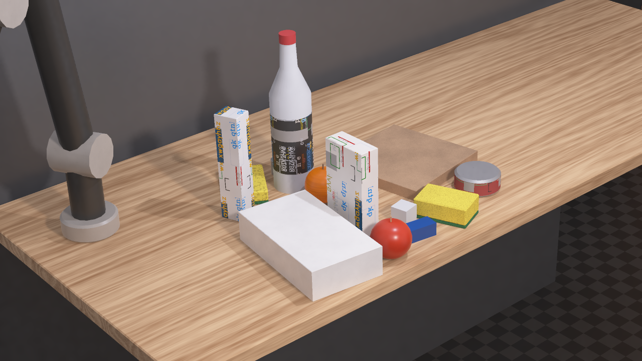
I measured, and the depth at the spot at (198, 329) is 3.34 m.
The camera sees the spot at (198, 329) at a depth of 3.34 m.
